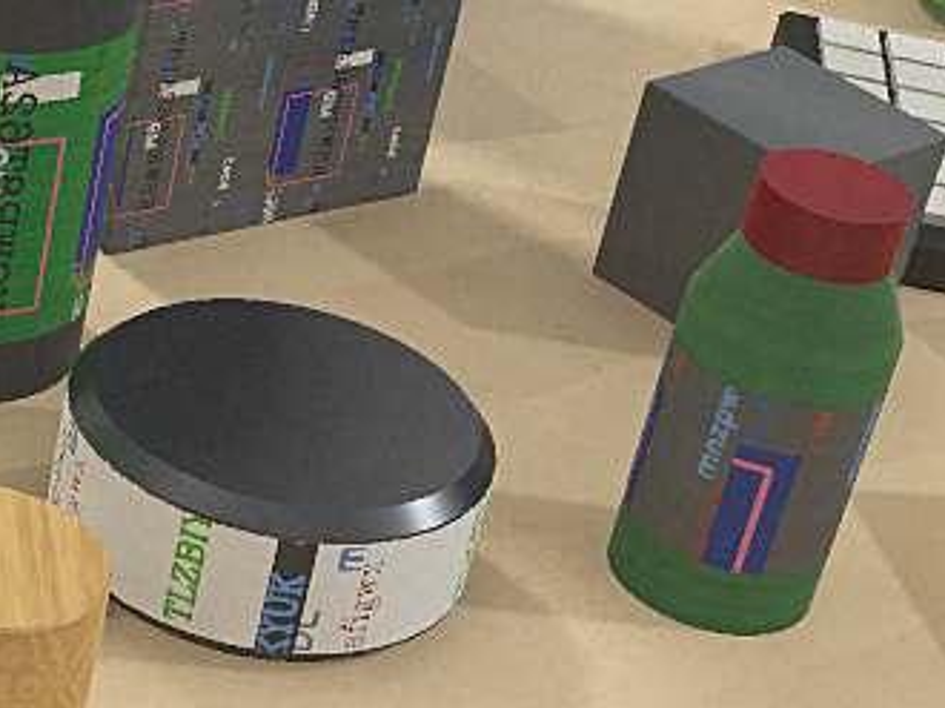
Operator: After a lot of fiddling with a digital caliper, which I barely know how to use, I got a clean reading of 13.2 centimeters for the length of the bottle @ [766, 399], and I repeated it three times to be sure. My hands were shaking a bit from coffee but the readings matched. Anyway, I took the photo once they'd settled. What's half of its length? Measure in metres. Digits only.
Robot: 0.066
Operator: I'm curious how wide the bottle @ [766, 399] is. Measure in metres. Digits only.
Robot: 0.058
